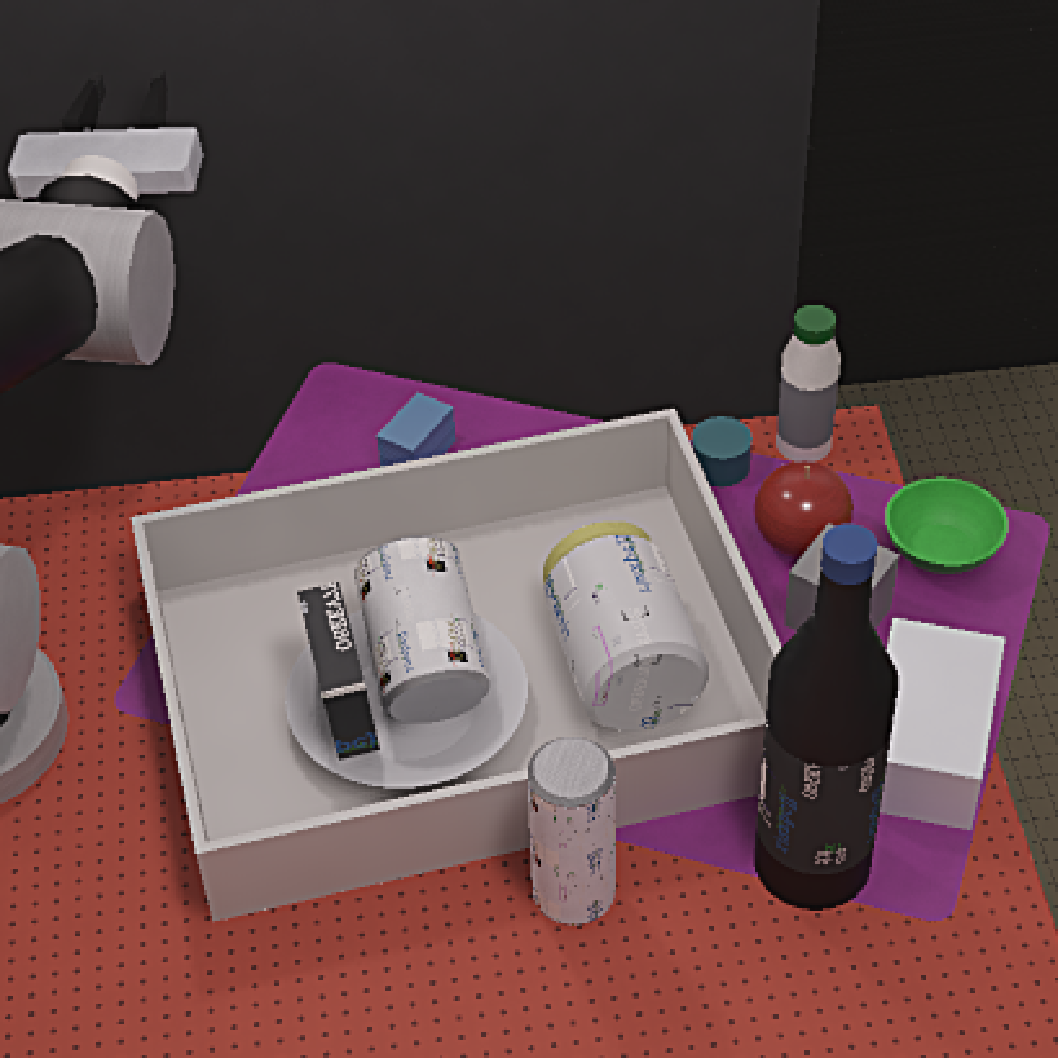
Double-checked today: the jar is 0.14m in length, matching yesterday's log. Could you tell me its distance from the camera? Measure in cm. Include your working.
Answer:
True size = 14.0 cm (given)
Opposite edges: (586, 526), (659, 722)
Size in pixels = √((659 − 586)² + (722 − 526)²) = 209 px
Focal length ≈ 2150 px
Distance = focal length × true size ÷ size in pixels = 2150 × 14.0 ÷ 209 = 144.0 cm
